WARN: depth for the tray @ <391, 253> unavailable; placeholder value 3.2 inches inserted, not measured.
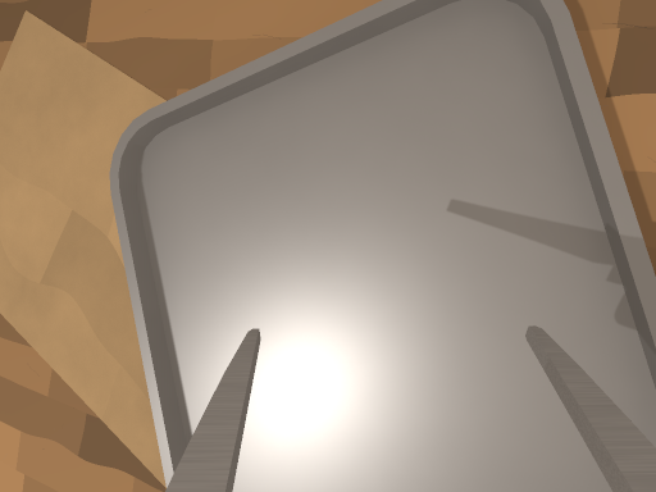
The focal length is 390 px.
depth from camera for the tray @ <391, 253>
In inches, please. 8.3
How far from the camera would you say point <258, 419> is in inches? 9.3
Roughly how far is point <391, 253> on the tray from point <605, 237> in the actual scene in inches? 3.9
